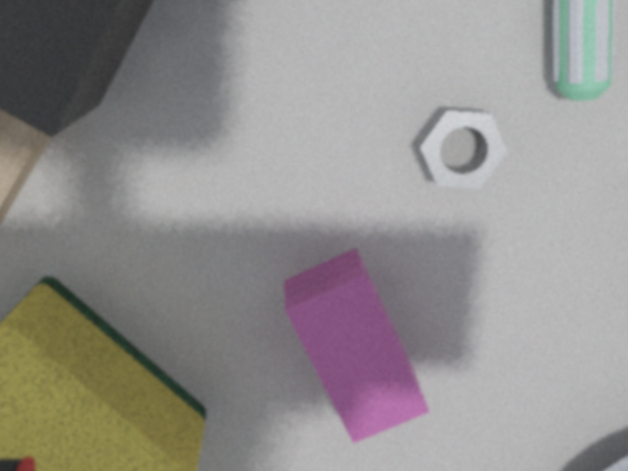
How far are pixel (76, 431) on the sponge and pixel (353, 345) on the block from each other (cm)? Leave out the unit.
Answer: 7.3
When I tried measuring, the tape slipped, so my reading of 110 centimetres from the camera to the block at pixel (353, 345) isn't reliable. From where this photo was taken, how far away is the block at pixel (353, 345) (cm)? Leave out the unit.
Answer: 21.7
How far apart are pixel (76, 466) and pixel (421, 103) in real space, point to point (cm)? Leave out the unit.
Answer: 12.8
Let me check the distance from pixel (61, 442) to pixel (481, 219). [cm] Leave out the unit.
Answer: 12.5
